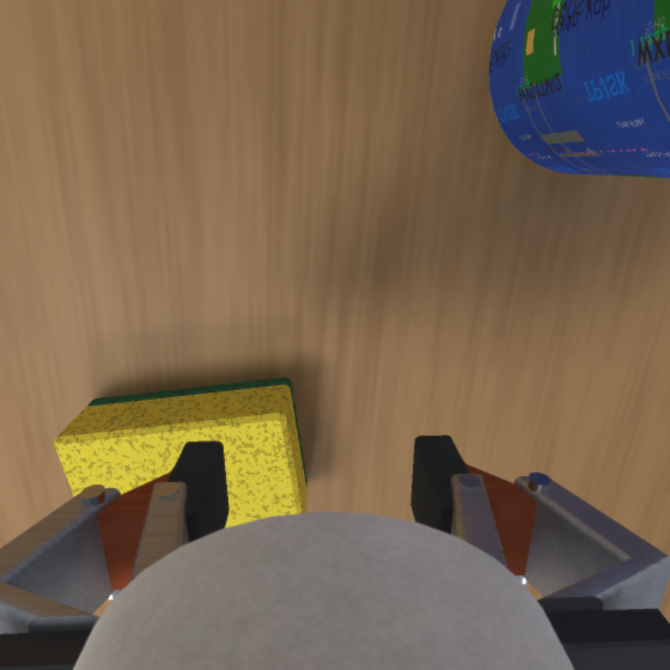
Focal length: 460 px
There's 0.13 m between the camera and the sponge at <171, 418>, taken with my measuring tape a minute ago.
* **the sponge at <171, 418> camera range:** 0.13 m
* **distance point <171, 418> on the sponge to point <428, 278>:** 0.084 m
